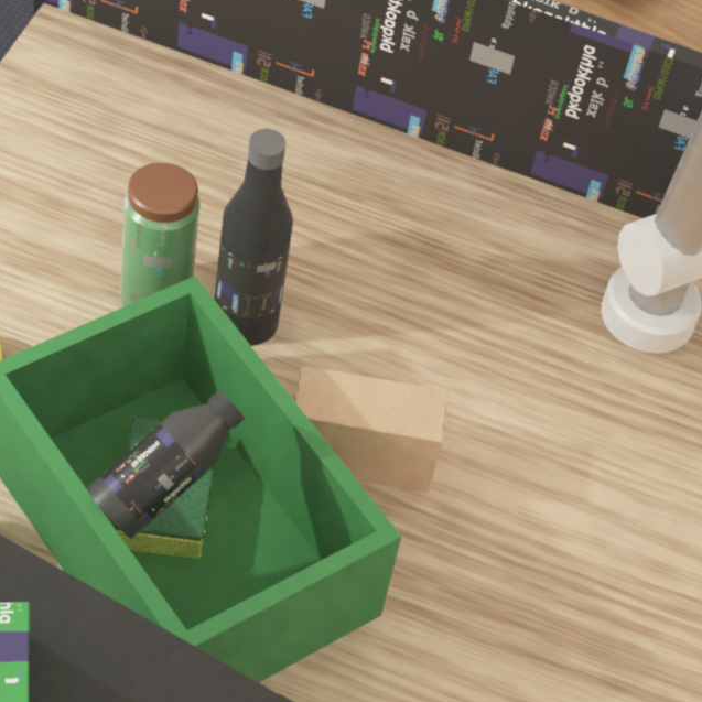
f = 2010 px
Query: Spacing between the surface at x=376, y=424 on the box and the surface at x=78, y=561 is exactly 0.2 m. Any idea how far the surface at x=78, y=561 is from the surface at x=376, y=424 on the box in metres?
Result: 0.2 m.
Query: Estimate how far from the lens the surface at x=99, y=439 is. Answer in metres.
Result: 1.27 m.
